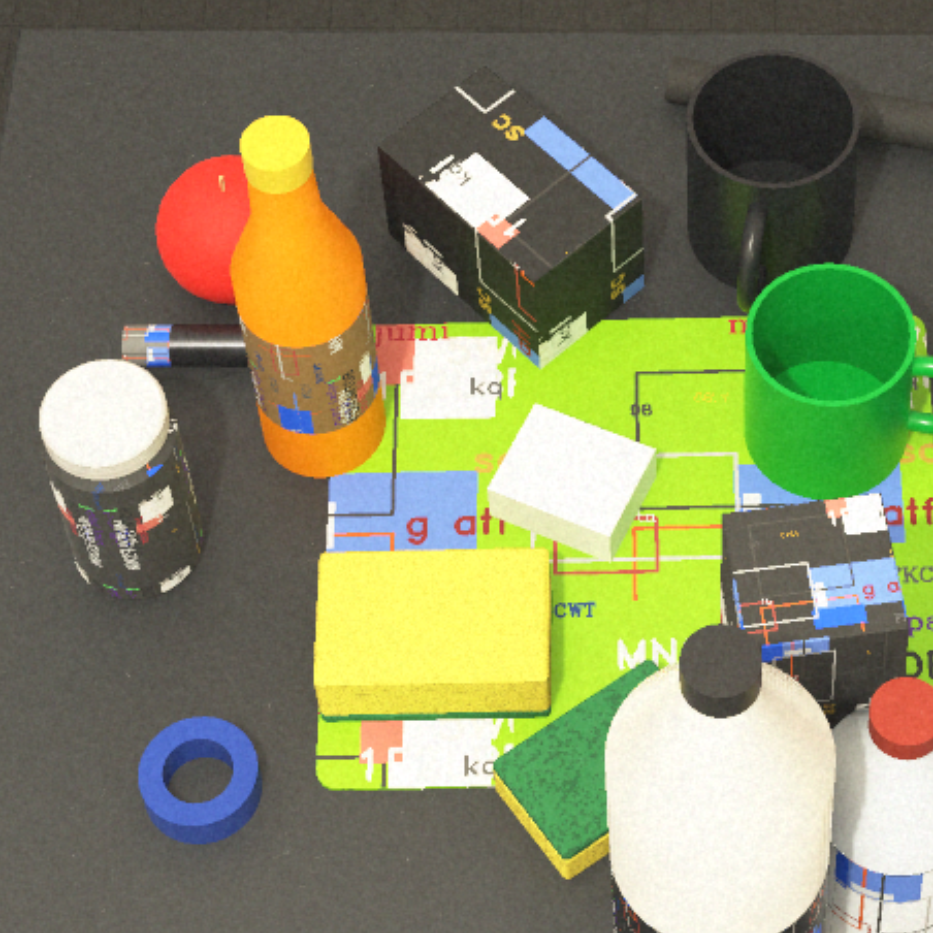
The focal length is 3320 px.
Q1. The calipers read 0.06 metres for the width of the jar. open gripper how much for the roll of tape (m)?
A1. About 0.05 metres.

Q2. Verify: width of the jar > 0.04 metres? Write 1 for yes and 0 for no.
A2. 1

